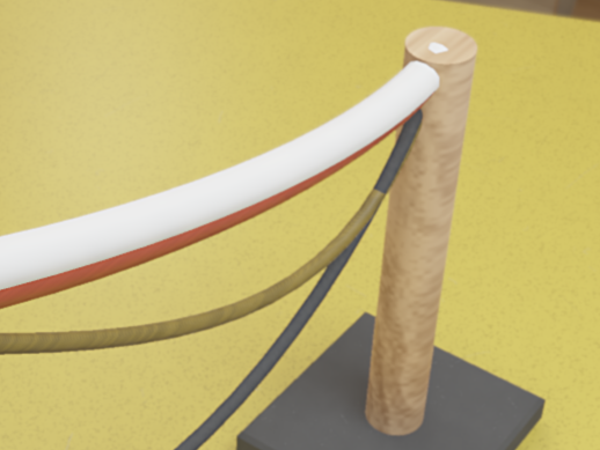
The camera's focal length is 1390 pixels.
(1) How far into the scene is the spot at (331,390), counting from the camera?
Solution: 22.8in.
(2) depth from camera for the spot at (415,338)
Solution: It's about 20.7in away.
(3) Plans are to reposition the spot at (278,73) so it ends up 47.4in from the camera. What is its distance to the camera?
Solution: It's roughly 31.5in from the lens.
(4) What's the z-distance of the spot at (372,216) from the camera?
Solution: The camera is 18.2in from the spot at (372,216).
